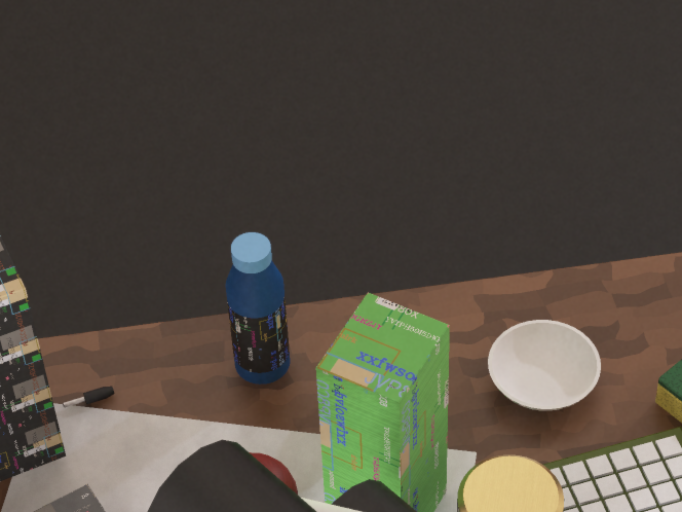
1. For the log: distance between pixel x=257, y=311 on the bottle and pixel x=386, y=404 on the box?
0.22 m.
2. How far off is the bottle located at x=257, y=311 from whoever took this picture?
1.49 m.
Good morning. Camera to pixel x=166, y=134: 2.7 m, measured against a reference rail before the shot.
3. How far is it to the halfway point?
1.35 m.
